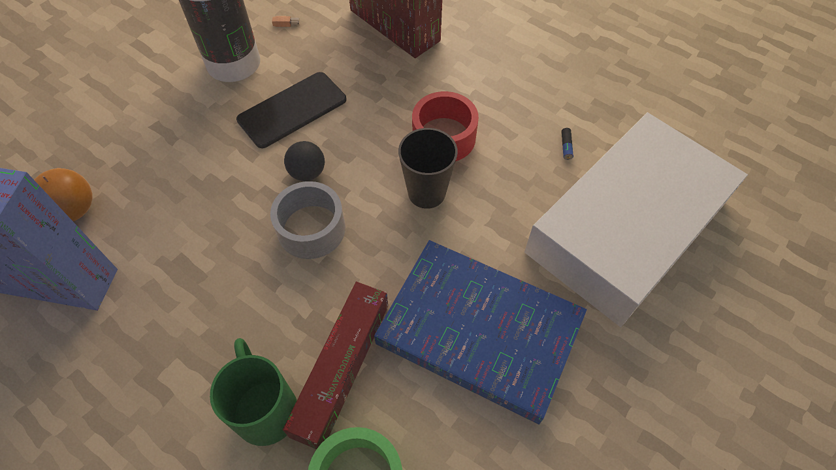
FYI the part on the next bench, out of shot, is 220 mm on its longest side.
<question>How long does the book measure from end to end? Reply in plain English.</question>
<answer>Looks like 216 mm.</answer>
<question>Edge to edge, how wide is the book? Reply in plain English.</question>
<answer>Maybe 152 mm.</answer>
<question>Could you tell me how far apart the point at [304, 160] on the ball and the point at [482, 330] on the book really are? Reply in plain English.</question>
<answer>My estimate is 334 mm.</answer>
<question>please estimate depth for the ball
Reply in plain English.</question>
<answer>It's about 834 mm away.</answer>
